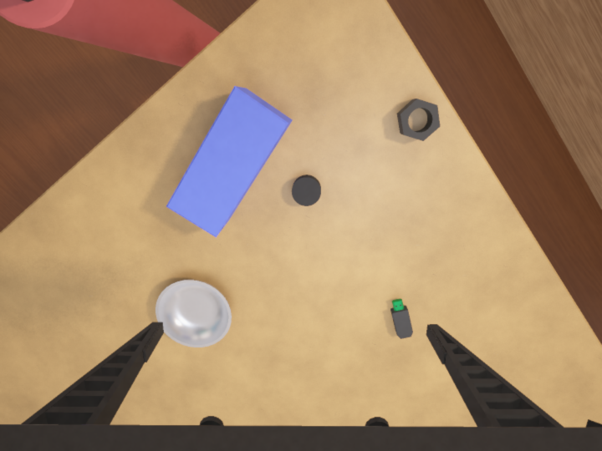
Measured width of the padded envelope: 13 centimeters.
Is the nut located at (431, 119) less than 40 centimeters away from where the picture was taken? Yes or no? yes
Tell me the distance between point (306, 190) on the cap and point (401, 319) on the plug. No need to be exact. around 17 centimeters
